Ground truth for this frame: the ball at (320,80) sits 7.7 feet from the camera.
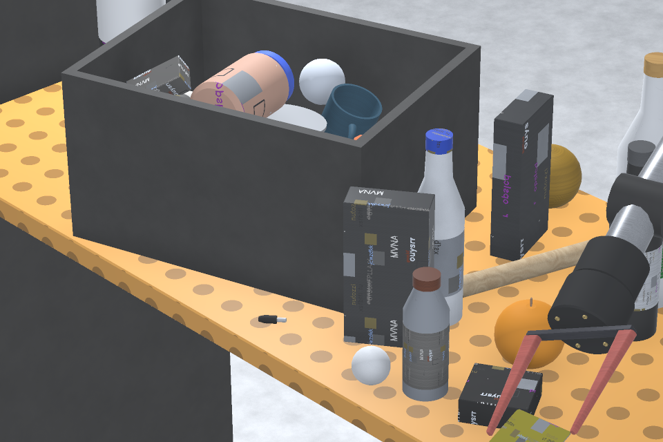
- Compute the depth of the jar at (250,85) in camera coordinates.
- 7.4 feet
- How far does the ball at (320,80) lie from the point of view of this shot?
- 7.7 feet
